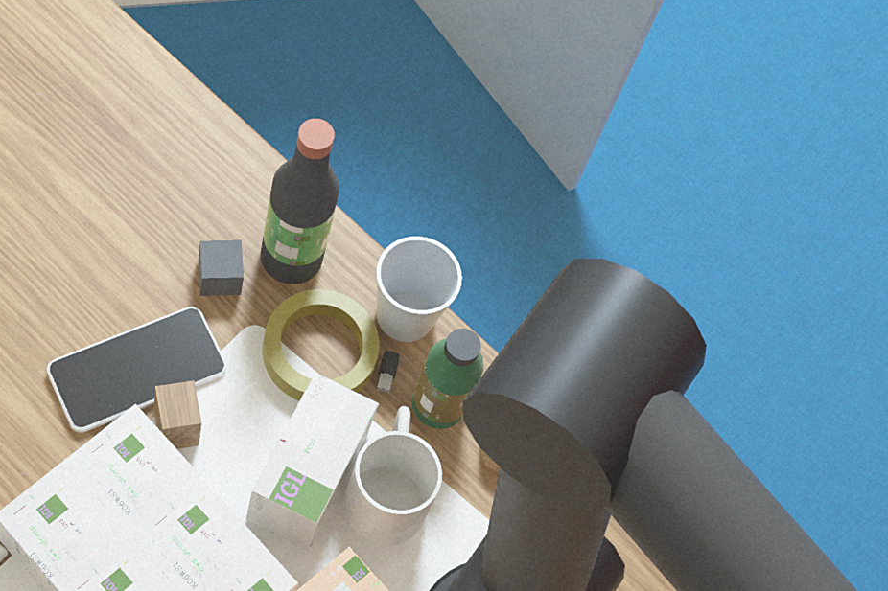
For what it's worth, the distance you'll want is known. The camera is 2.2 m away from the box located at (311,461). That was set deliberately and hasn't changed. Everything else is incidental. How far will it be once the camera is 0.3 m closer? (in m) 1.9 m
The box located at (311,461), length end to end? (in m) Approximately 0.19 m
